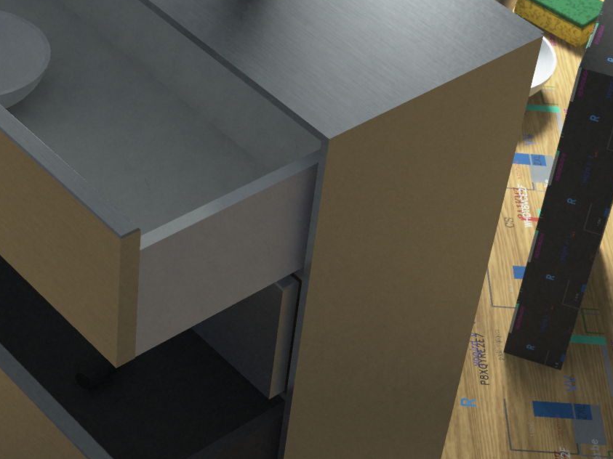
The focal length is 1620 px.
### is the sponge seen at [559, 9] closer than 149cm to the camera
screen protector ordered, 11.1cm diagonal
no

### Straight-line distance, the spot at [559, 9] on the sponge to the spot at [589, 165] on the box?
55.9cm

